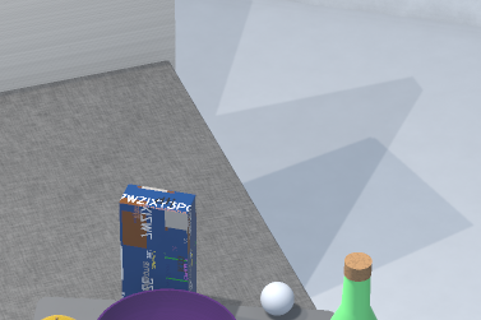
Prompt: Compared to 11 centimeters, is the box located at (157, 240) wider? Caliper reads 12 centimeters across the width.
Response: yes

